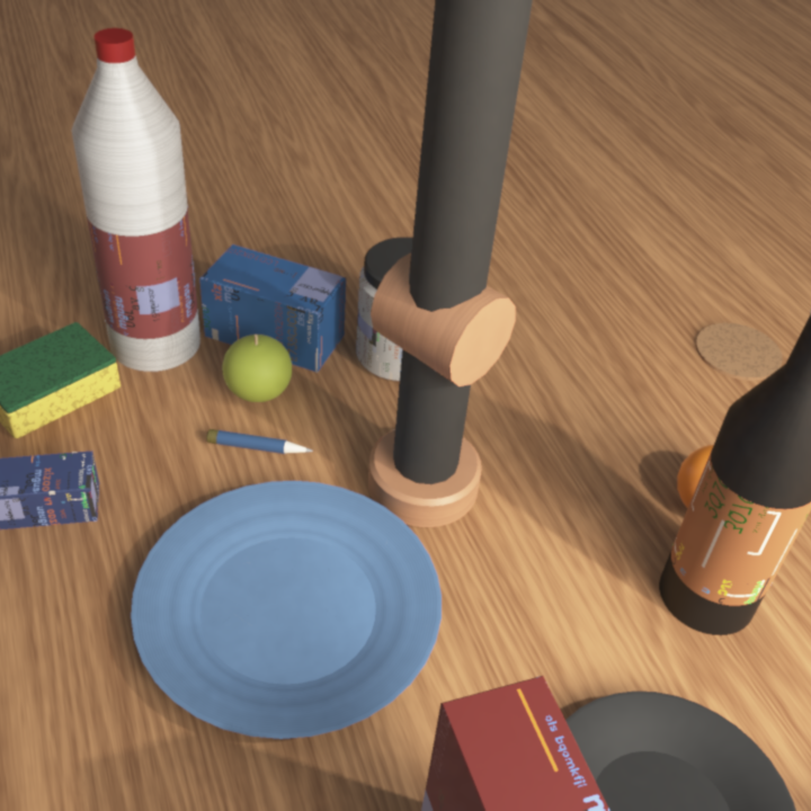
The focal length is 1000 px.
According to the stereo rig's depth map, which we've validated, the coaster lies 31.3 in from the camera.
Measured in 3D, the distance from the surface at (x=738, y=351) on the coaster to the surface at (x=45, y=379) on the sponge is 20.9 in.
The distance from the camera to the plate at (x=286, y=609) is 23.5 in.
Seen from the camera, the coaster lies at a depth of 31.3 in.
